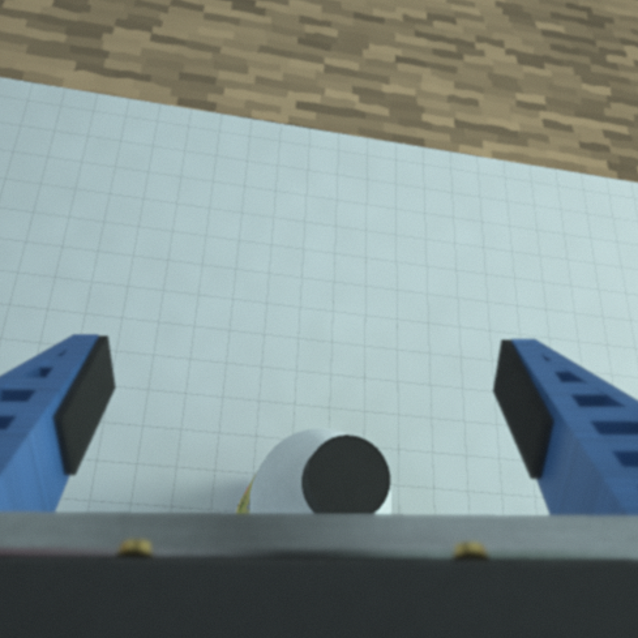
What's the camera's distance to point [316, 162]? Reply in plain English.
Seen from the camera, point [316, 162] lies at a depth of 472 millimetres.

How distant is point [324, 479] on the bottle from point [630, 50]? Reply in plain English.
A straight line from point [324, 479] on the bottle to point [630, 50] would be 1937 millimetres long.

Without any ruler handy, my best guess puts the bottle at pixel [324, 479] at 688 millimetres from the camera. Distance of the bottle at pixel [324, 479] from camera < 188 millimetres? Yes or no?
no

